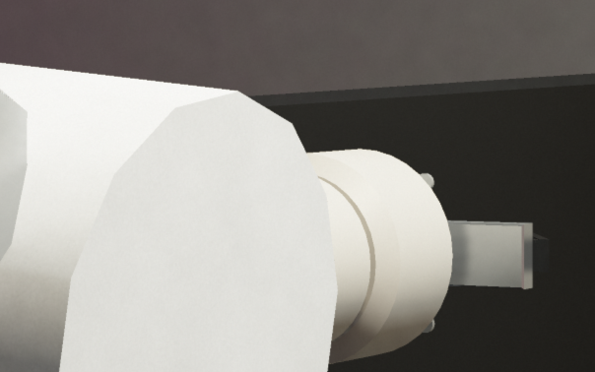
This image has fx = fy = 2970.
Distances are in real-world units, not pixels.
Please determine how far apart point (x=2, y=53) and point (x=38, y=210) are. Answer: 396.2 centimeters
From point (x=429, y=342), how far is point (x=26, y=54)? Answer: 354.1 centimeters
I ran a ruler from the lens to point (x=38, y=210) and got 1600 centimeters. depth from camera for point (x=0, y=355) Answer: 60 centimeters
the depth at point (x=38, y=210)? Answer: It looks closer to 60.5 centimeters, so I'd double-check that 1600 centimeters.
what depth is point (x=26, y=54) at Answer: 450.3 centimeters
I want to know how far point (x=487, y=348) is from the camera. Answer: 101.1 centimeters
